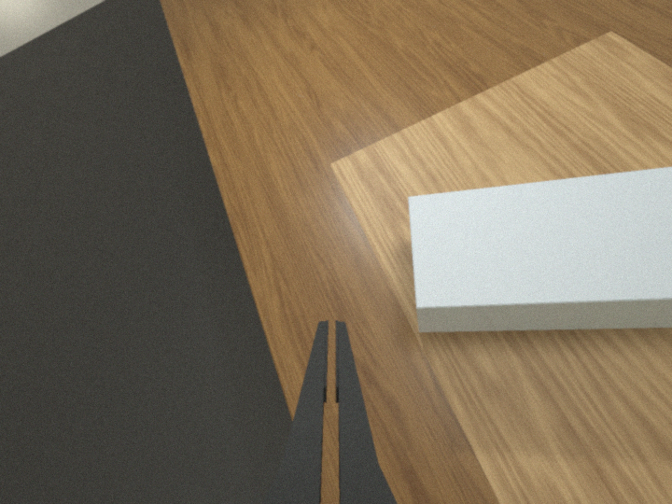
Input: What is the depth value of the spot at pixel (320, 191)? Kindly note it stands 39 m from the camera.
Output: I think there's been a mix-up: it looks like 39.4 cm, not 39 m.
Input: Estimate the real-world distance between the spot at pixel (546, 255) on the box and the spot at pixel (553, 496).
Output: 16.5 cm
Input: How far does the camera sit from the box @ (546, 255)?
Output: 22.3 cm
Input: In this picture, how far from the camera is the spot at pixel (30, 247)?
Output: 188.5 cm
